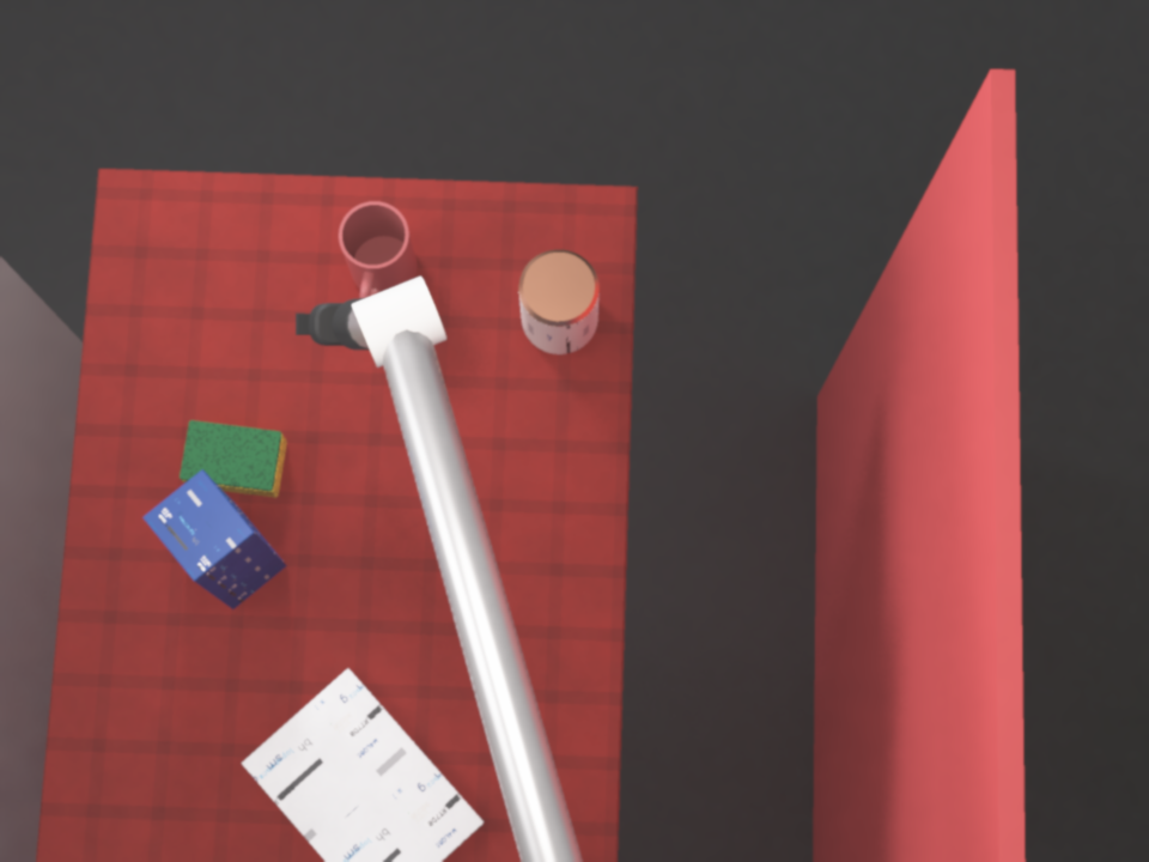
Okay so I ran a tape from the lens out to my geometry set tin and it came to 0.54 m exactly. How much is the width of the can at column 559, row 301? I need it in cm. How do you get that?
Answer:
Depth ≈ 180.8 cm
Opposite edges: (520, 301), (597, 301)
Size in the image = 597 - 520 = 77 px
Focal length ≈ 1970 px
Actual size = depth · size in the image / focal length = 180.8 · 77 / 1970 = 7.1 cm
